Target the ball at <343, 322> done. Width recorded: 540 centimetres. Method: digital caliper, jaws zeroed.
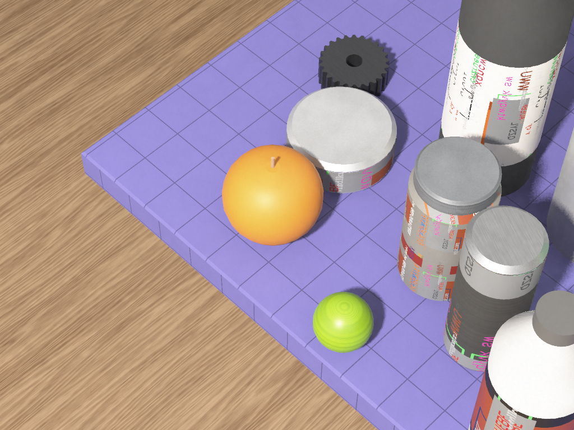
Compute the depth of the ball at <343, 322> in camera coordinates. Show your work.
540 centimetres can't be right, so I'll go by the picture.
Actual size: about 4.2 cm
Edge pixels: (313, 322), (373, 322)
Size in pixels = 373 - 313 = 60 px
Focal length: about 1290 px
Distance = focal length * actual size / size in pixels = 1290 * 4.2 / 60 = 90.3 cm
